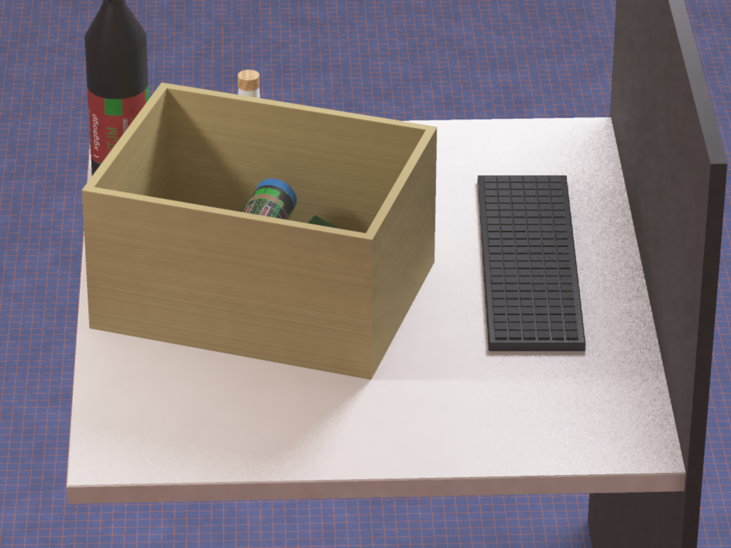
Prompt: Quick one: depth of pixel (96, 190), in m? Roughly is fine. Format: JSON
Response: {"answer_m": 4.1}

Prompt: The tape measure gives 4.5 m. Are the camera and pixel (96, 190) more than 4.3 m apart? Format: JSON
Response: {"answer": true}

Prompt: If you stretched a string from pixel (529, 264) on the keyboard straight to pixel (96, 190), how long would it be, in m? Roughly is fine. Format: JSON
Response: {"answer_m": 0.7}

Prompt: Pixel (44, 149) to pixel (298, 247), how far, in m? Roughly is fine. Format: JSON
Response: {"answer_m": 2.4}

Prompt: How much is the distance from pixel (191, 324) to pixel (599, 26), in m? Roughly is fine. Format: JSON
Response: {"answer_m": 2.8}

